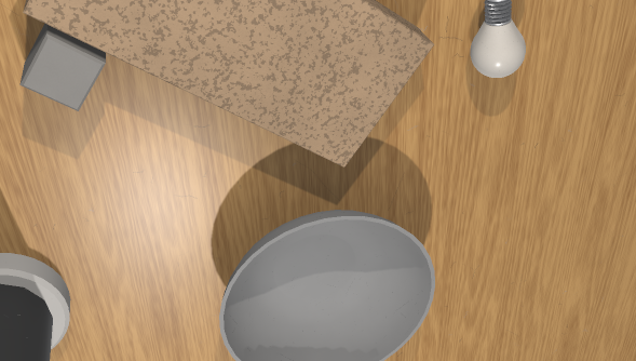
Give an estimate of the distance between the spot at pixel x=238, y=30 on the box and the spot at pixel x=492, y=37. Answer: 164 mm
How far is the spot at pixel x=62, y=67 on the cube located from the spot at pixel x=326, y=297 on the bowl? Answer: 283 mm
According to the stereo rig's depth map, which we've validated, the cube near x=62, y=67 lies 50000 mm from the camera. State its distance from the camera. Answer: It looks closer to 393 mm, so I'd double-check that 50000 mm.
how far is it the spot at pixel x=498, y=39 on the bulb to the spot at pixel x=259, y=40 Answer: 154 mm
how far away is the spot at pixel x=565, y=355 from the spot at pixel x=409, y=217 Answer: 264 mm
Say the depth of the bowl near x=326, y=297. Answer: 577 mm
